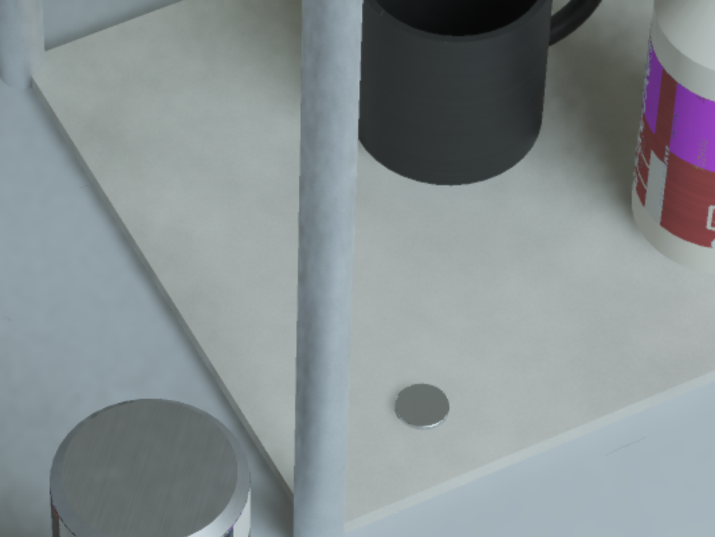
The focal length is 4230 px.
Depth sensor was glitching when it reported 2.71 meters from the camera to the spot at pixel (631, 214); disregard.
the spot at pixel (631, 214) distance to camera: 1.61 meters
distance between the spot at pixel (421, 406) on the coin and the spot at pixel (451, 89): 0.12 meters
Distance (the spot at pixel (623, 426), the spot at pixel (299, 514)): 0.14 meters
